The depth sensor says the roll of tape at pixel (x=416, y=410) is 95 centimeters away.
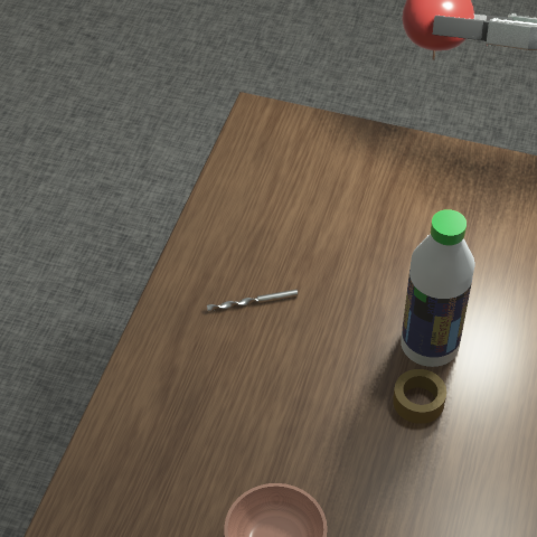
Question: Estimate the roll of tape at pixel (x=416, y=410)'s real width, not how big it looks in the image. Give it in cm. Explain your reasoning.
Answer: Depth ≈ 95.0 cm (from the question)
Opposite edges: (394, 396), (445, 396)
Size in pixels = 445 - 394 = 51 px
Focal length ≈ 1280 px
Physical size = depth × size in pixels / focal length = 95.0 × 51 / 1280 = 3.8 cm
